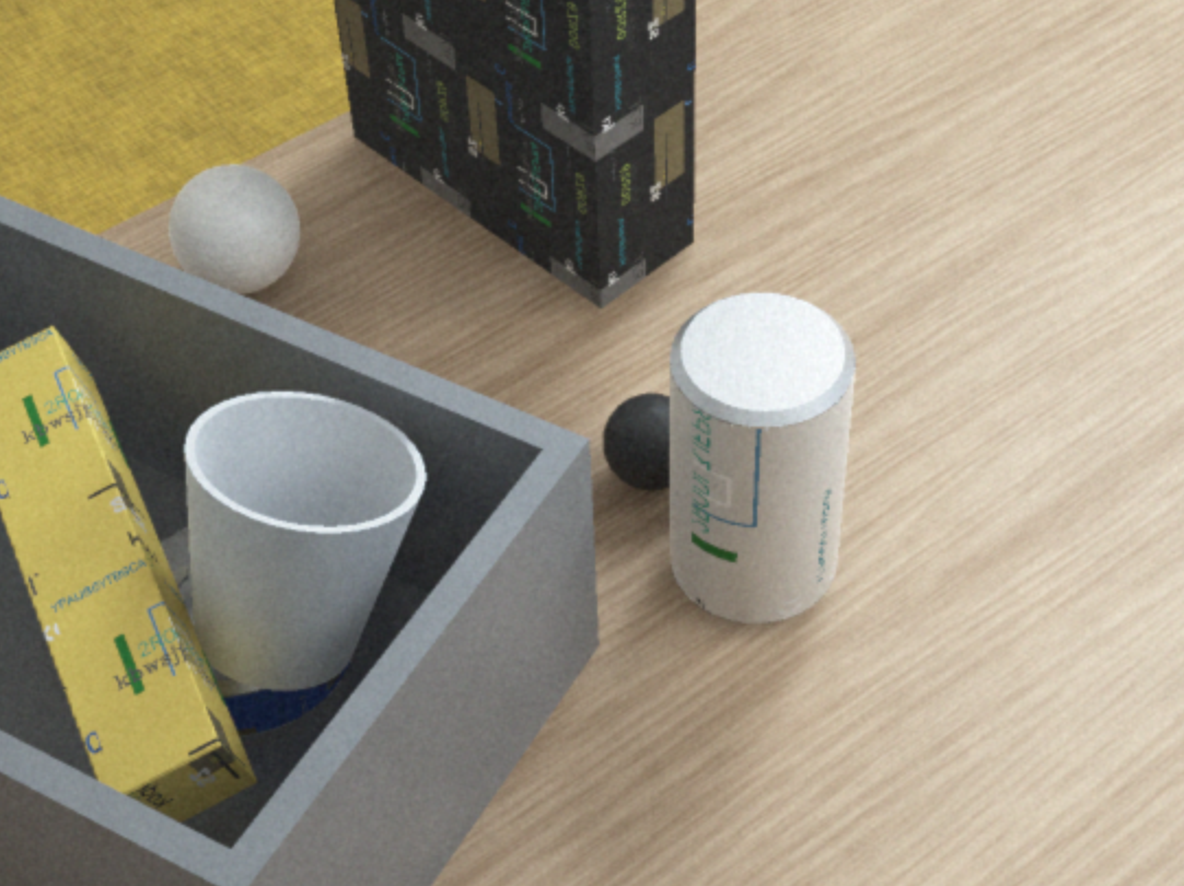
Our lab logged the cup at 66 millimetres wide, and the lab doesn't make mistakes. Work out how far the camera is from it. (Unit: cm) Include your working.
True size = 6.6 cm, as given
Opposite edges: (191, 541), (399, 541)
Size in the image = 399 - 191 = 208 px
Focal length ≈ 2090 px
Depth = focal length × true size / size in the image = 2090 × 6.6 / 208 = 66.3 cm
